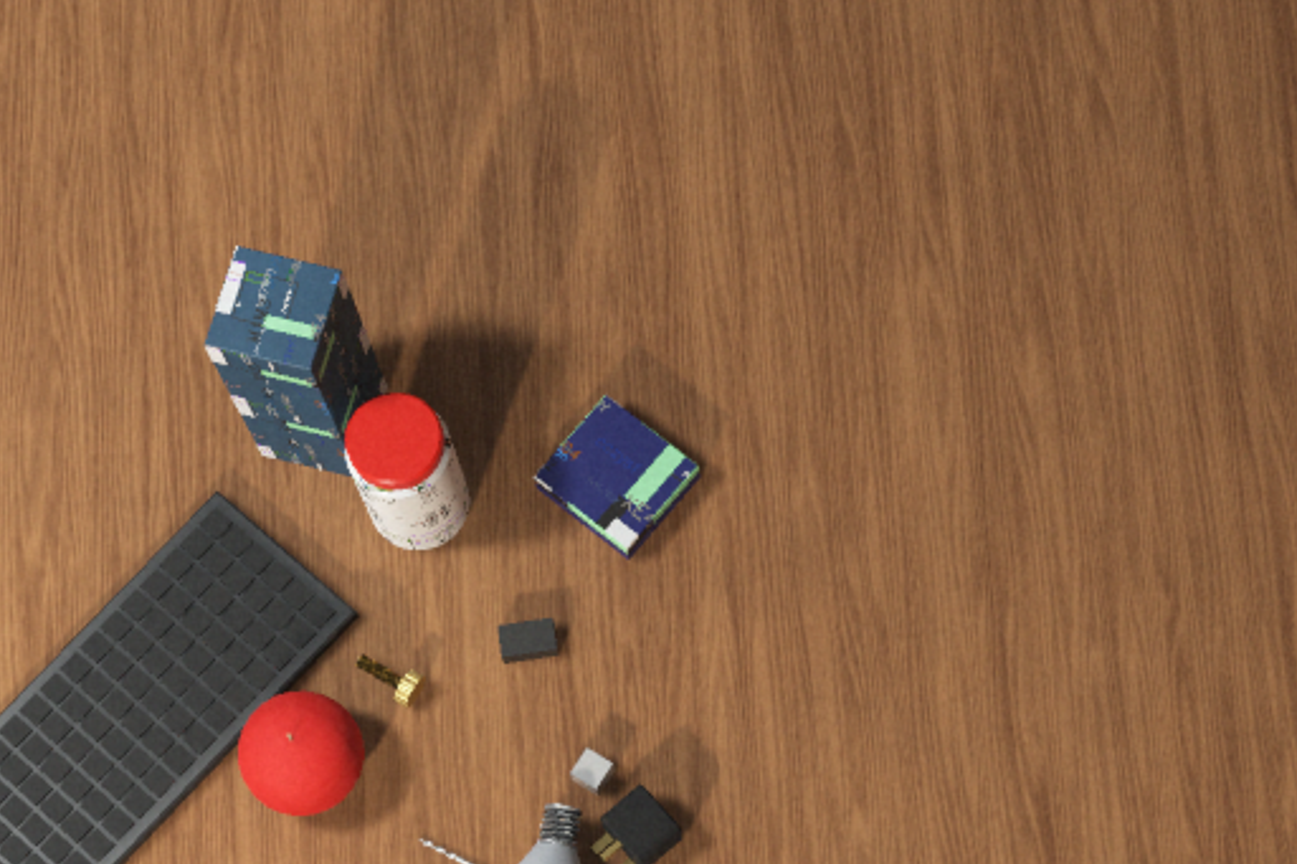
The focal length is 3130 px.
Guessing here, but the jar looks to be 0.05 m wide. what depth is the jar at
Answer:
Approx. 1.98 m.
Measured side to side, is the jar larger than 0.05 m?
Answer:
Yep.
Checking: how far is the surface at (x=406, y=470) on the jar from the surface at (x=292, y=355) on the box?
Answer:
Approx. 0.11 m.
